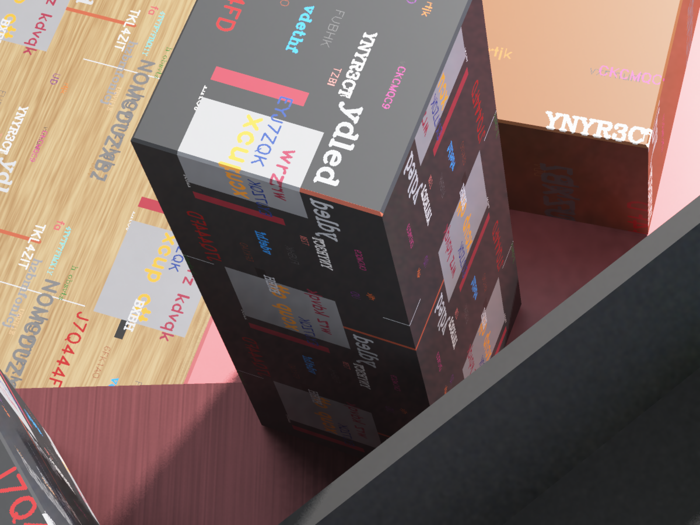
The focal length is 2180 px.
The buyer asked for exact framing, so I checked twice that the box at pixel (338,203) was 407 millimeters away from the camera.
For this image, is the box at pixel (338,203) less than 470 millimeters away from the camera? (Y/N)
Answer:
Y
